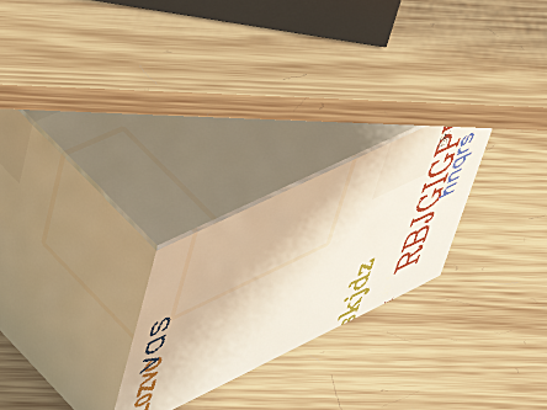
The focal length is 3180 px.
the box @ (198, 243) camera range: 0.83m
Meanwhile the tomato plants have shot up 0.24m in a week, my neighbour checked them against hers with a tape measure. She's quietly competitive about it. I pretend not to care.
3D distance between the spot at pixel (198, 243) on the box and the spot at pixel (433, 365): 0.12m
